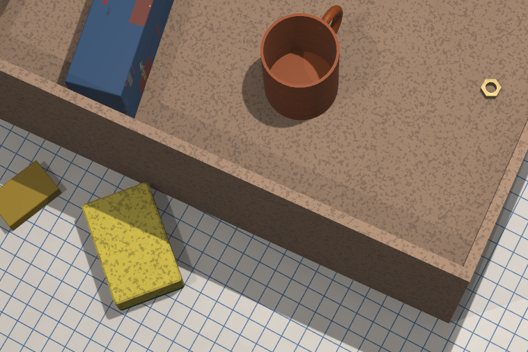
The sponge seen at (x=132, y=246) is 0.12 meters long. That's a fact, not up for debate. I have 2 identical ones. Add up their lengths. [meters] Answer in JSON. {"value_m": 0.24}
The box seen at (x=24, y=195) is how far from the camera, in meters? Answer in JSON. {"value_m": 1.56}
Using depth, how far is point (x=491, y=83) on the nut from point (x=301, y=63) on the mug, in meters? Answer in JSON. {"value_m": 0.21}
